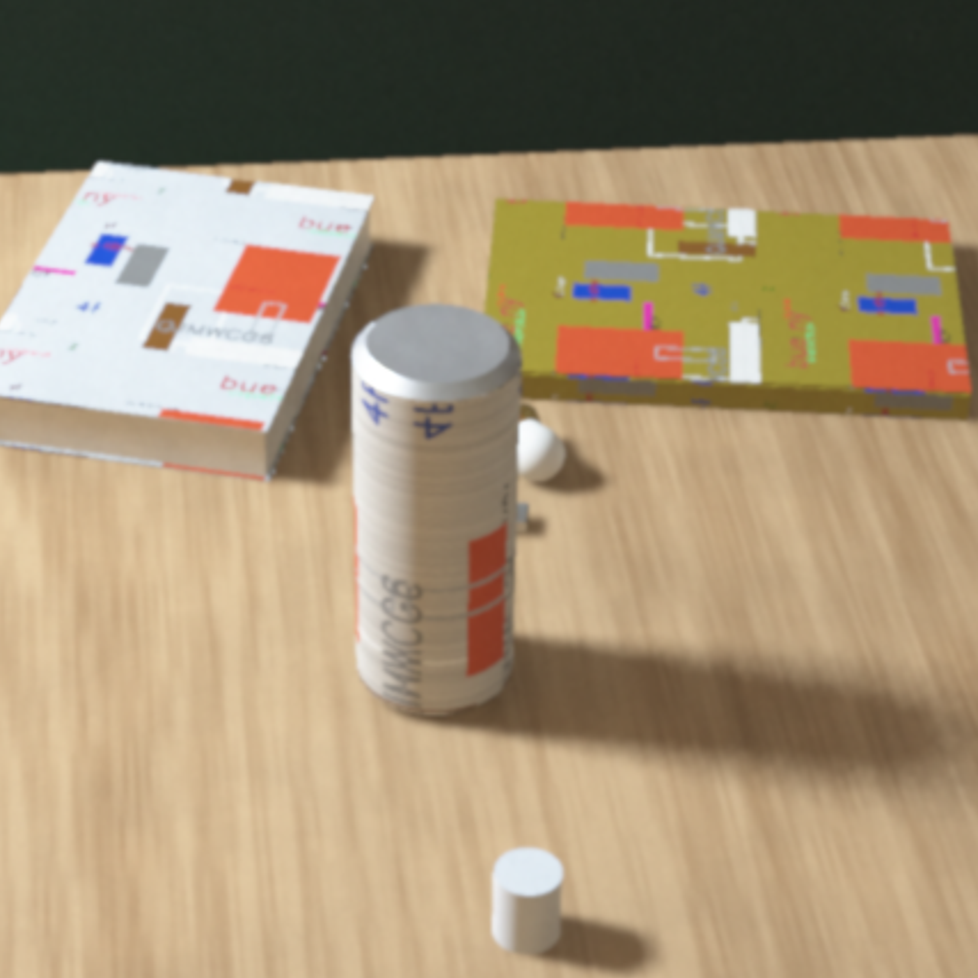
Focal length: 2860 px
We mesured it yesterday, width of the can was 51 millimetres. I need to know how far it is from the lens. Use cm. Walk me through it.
True size ≈ 5.1 cm (your figure)
Endpoints: (356, 510), (516, 510)
Size in pixels = 516 - 356 = 160 px
Depth = focal length * true size / size in pixels = 2860 * 5.1 / 160 = 91.2 cm
